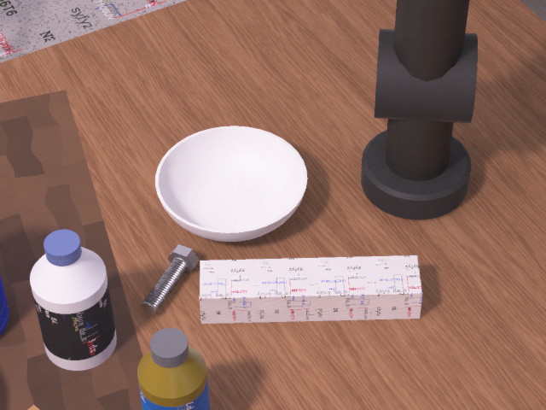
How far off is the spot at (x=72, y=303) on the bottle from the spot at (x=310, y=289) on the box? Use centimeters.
About 21.6 cm
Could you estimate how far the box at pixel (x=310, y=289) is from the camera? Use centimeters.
About 114 cm
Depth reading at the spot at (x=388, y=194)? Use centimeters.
About 123.2 cm
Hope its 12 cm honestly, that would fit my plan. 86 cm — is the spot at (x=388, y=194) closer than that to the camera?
Nope
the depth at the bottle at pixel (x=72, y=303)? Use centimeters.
About 106 cm
